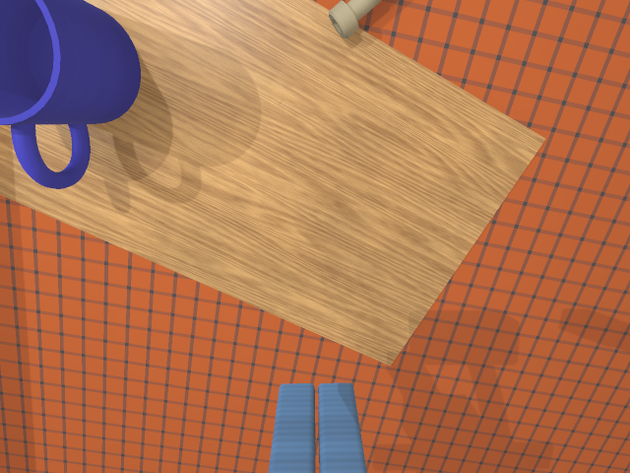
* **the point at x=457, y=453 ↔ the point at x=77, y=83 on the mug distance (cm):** 42
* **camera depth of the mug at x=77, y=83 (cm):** 18
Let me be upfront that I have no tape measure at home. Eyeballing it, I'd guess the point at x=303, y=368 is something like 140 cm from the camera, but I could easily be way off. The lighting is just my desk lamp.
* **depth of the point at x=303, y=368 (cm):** 31
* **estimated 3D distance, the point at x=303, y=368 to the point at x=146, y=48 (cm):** 27
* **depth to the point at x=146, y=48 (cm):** 23
